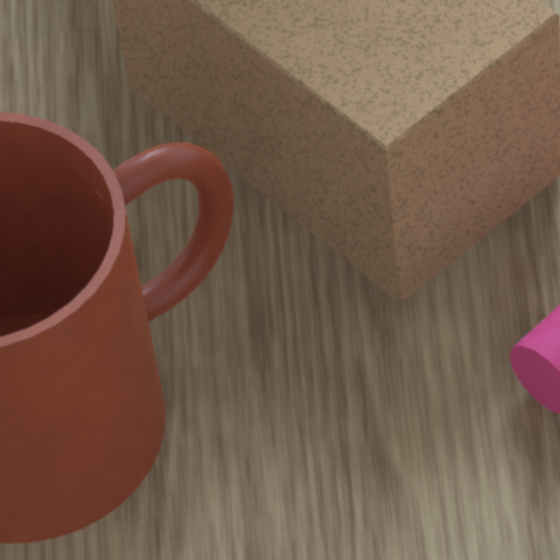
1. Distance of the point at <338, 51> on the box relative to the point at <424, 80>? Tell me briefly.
approx 2.7 cm
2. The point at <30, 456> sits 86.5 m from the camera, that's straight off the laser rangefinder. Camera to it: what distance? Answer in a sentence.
About 86.5 cm, going by the photo. Is 86.5 m a typo?
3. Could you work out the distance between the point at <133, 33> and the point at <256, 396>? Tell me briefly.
Somewhere around 12.2 cm.
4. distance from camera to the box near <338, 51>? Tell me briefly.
Close to 90.2 cm.
